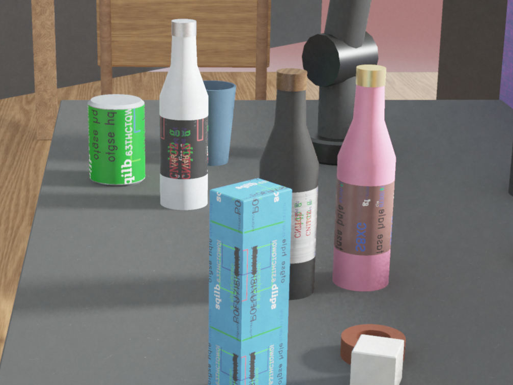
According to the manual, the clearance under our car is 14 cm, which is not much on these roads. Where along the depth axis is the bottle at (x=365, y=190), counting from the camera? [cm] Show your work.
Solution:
Physical size ~ 23.5 cm
Edge pixels: (359, 291), (371, 64)
Apparent size = sqrt((371 - 359)**2 + (291 - 64)**2) = 227 px
Focal length ~ 1200 px
Distance = focal length * physical size / apparent size = 1200 * 23.5 / 227 = 124.2 cm
